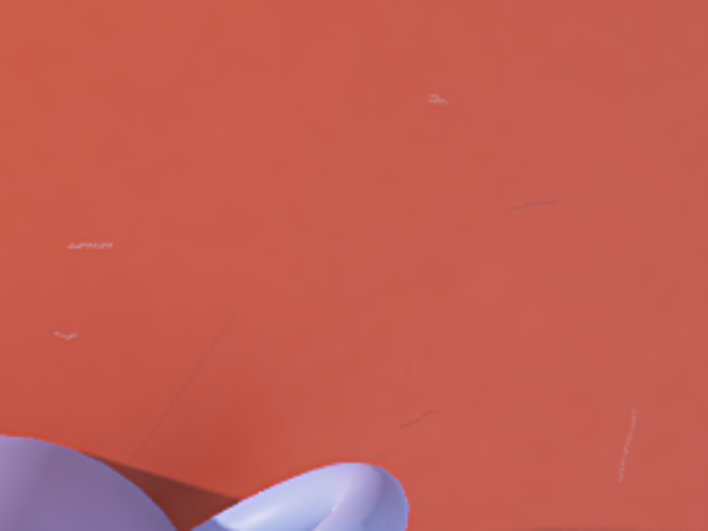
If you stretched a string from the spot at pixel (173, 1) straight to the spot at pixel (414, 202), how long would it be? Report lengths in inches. ~2 in
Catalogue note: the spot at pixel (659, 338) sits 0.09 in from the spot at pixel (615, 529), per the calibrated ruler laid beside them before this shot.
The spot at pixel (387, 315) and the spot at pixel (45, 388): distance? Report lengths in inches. Close to 2.3 in.
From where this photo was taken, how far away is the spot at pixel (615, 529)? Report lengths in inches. 11.2 in from the camera.
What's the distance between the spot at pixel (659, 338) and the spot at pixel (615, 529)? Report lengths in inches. About 1.3 in, going by the photo. Is 0.09 in a typo?
